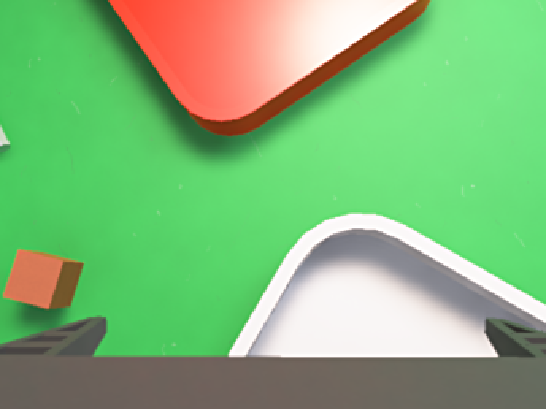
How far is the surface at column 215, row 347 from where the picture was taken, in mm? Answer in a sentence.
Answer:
The distance from the camera to the surface at column 215, row 347 is 266 millimetres.
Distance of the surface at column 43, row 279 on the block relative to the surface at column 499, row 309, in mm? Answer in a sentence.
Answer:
The surface at column 43, row 279 on the block and the surface at column 499, row 309 are 218 millimetres apart.
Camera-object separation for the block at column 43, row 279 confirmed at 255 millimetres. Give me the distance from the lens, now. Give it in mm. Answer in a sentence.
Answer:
The camera is separated from the block at column 43, row 279 by 255 millimetres.
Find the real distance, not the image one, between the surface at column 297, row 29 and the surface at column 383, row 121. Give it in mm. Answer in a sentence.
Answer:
Going straight from the surface at column 297, row 29 to the surface at column 383, row 121 covers 68 millimetres.
